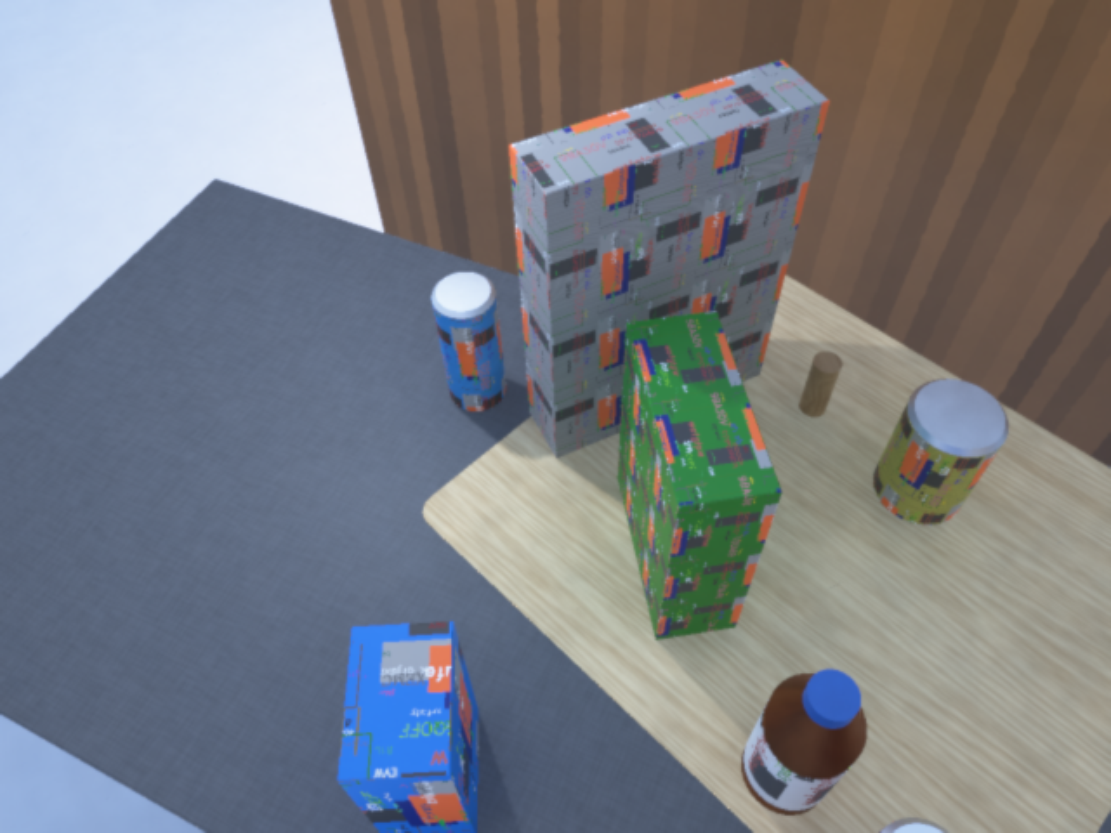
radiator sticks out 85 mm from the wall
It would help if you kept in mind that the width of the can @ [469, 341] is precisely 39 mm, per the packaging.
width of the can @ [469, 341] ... 39 mm
